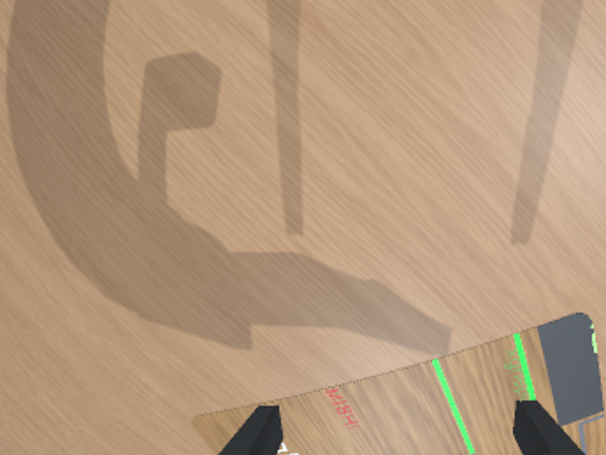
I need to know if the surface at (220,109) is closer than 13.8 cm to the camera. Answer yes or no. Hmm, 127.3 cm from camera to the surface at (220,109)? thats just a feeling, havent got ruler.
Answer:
no
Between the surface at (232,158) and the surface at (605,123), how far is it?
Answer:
approximately 16.5 cm
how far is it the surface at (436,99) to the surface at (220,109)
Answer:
approximately 9.4 cm
